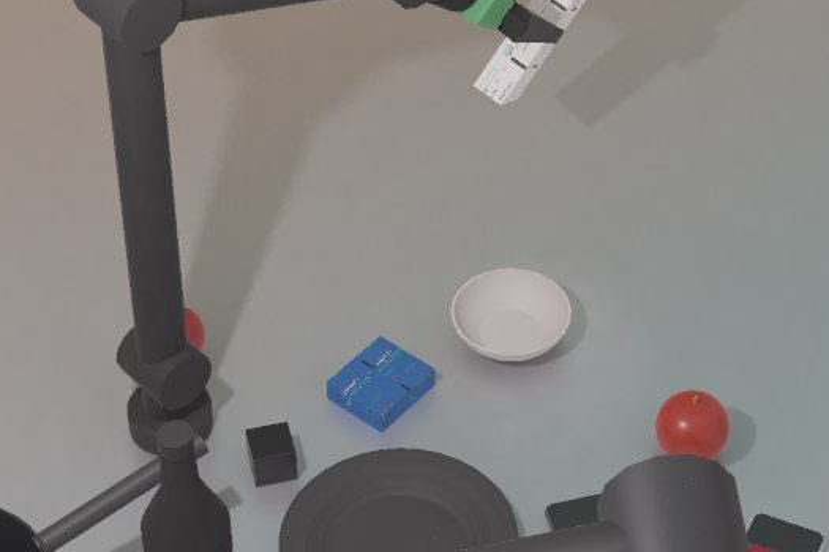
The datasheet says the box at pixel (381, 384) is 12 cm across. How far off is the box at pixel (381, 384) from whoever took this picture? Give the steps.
True size = 12.0 cm, as given
Edges: (349, 411), (412, 355)
Size in the image = √((412 - 349)² + (411 - 355)²) = 84 px
Focal length ≈ 2400 px
Distance from the camera = focal length · true size / size in the image = 2400 · 12.0 / 84 = 342.9 cm
